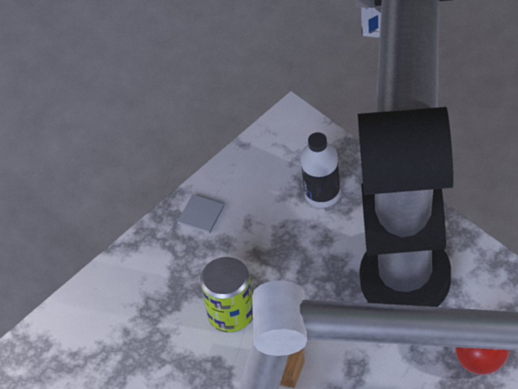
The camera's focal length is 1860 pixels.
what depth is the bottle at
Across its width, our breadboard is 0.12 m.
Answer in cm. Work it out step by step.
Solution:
True size ~ 5.7 cm
Edges: (302, 171), (338, 168)
Size in the image = sqrt((338 - 302)**2 + (171 - 168)**2) = 36 px
Distance from the camera = focal length * true size / size in the image = 1860 * 5.7 / 36 = 294.5 cm
